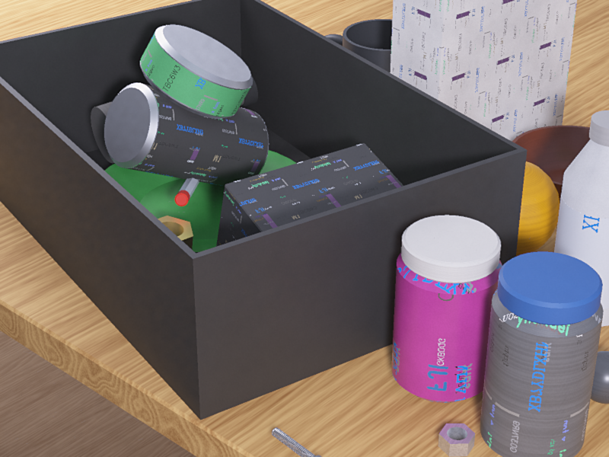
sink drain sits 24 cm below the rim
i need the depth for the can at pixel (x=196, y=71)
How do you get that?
Physical span ≈ 8.3 cm
Edge pixels: (148, 45), (243, 99)
Apparent span = √((243 - 148)² + (99 - 45)²) = 109 px
Focal length ≈ 1260 px
Distance from the camera = focal length × physical span / apparent span = 1260 × 8.3 / 109 = 95.9 cm
